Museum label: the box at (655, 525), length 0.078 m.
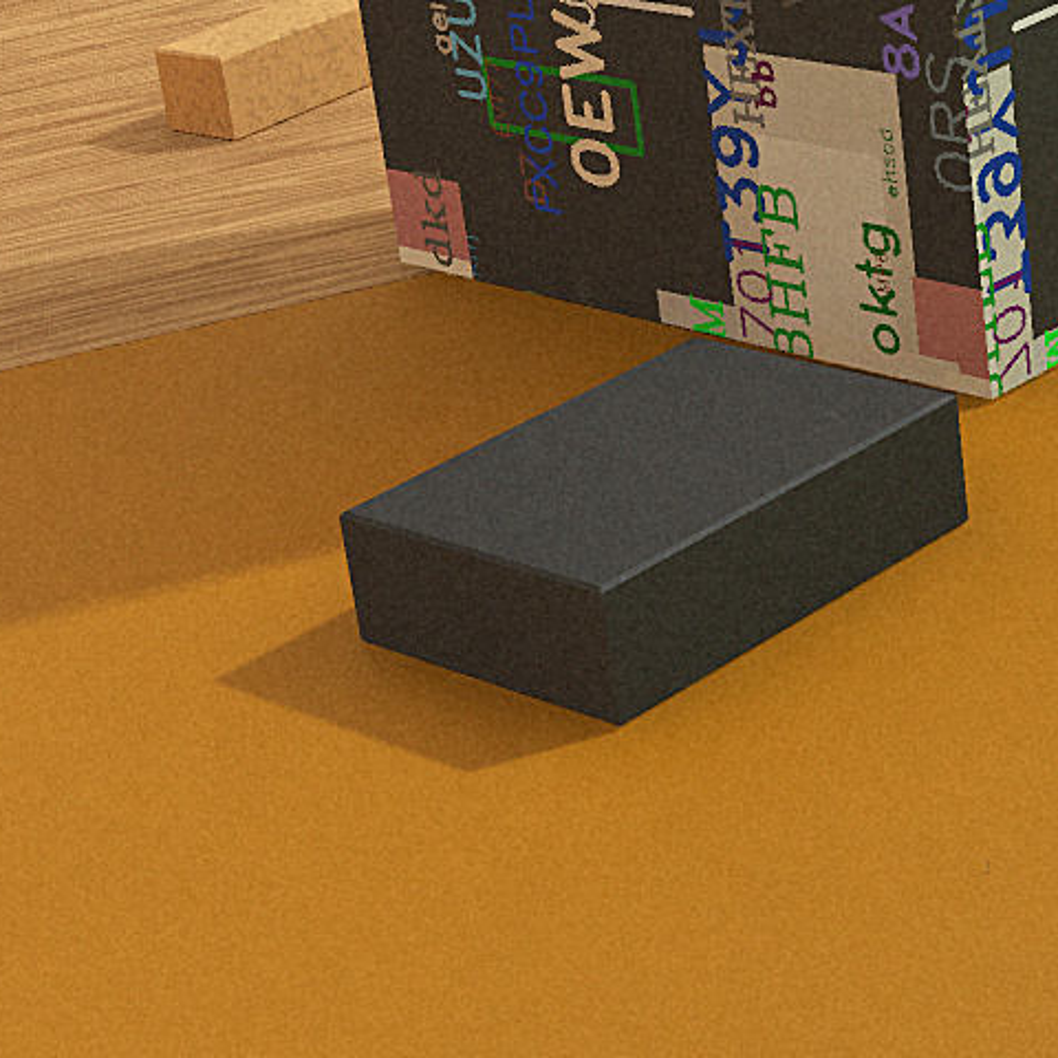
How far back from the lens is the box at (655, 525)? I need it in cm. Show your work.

True size ≈ 7.8 cm (from the question)
Edges: (409, 655), (938, 392)
Size in the image = √((938 − 409)² + (655 − 392)²) = 591 px
Focal length ≈ 3420 px
Depth = focal length × true size ÷ size in the image = 3420 × 7.8 ÷ 591 = 45.1 cm
